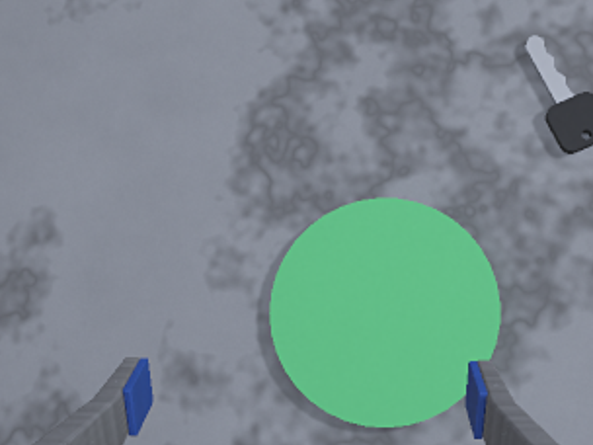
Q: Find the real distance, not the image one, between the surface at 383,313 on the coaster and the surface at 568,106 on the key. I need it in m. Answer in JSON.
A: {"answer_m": 0.112}
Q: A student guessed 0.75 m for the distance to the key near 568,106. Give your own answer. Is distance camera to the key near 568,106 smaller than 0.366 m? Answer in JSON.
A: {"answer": true}
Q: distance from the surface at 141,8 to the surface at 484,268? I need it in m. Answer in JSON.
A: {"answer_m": 0.196}
